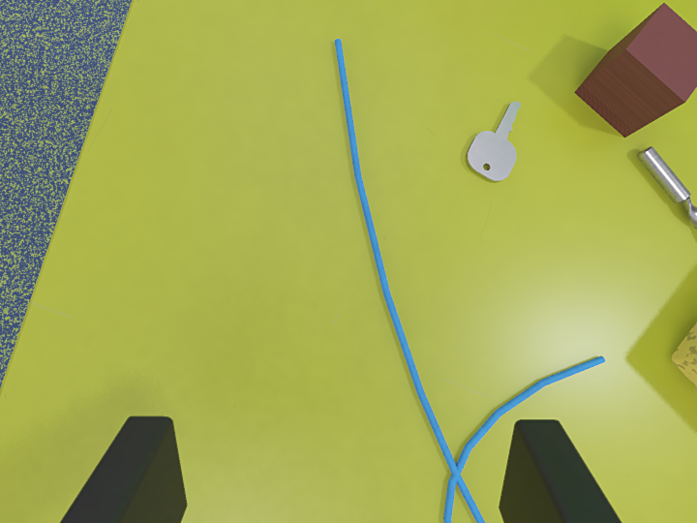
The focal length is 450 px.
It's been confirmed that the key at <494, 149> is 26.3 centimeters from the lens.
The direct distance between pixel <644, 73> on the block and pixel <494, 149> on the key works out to 8.7 centimeters.
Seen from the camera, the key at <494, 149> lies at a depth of 26.3 centimeters.
